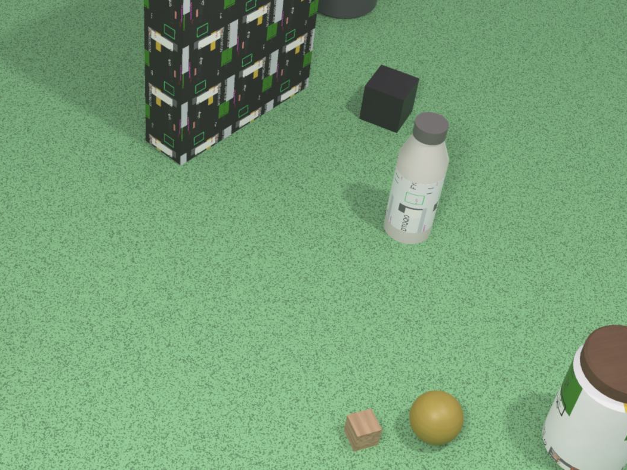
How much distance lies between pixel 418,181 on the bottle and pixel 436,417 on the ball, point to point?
22.8 cm
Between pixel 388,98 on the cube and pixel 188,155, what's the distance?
21.7 cm
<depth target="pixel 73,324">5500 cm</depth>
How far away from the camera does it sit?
That 5500 cm doesn't fit this picture. I'd estimate 87.9 cm.
